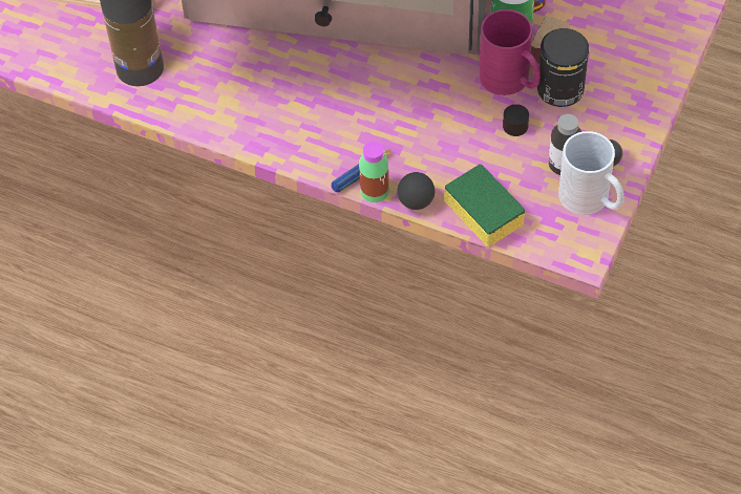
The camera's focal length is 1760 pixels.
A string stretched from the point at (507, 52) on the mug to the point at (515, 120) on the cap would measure 10 centimeters.
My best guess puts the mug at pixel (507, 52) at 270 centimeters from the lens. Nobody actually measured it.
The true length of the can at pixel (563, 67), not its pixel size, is 12 centimeters.
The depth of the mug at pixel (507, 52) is 269 centimeters.
